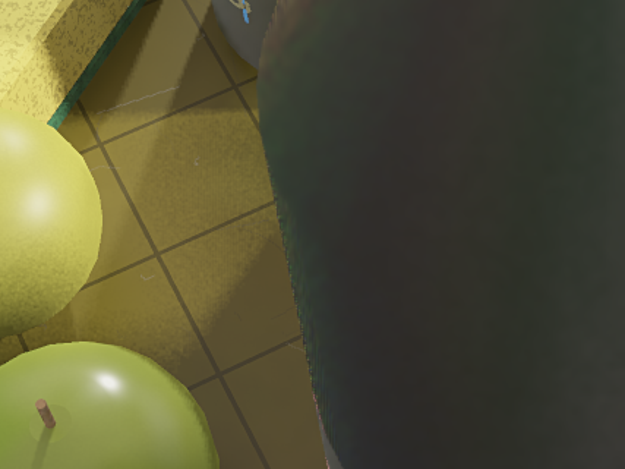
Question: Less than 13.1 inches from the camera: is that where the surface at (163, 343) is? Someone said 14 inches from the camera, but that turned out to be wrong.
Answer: Nope

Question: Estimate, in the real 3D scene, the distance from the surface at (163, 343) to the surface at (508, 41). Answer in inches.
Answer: 12

